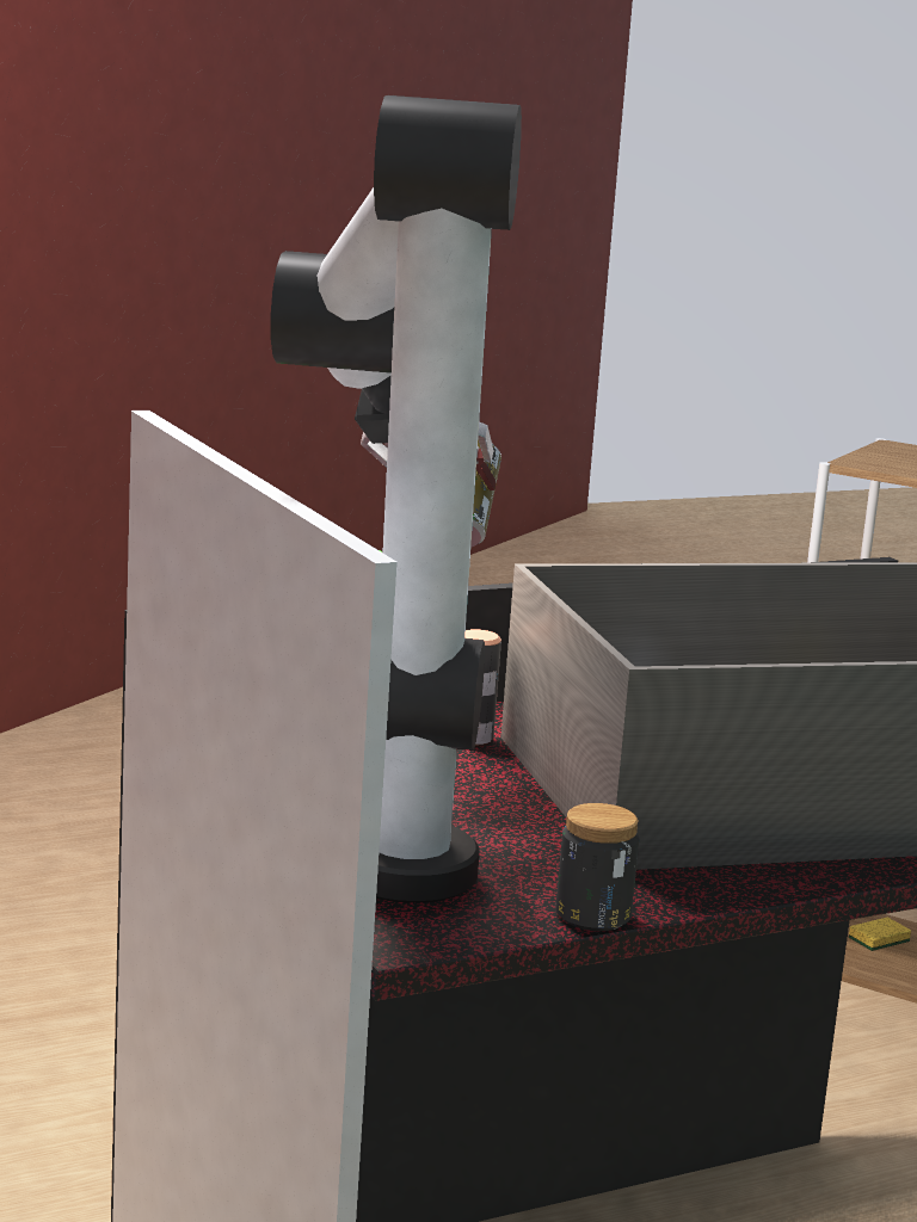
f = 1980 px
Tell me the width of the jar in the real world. around 0.07 m
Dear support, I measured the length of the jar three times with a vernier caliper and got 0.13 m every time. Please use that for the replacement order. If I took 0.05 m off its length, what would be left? 0.08 m
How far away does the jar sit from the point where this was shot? around 1.99 m
